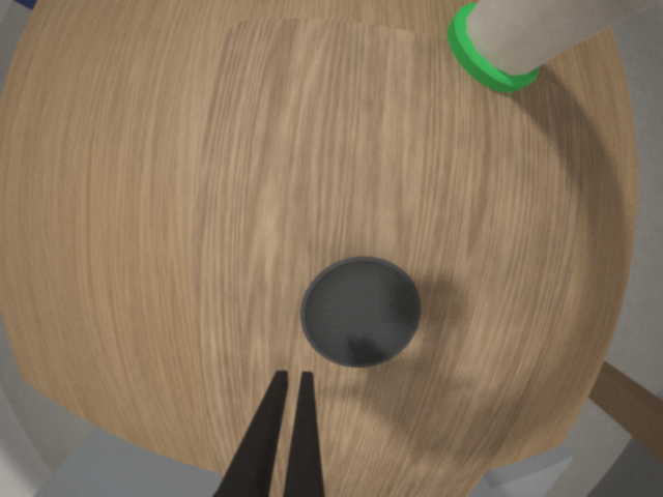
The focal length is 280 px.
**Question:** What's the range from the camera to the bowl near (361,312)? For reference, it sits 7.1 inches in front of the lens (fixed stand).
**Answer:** You said it's 7.1 inches.

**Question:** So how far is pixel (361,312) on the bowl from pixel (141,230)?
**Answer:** Straight line: 6.8 inches.

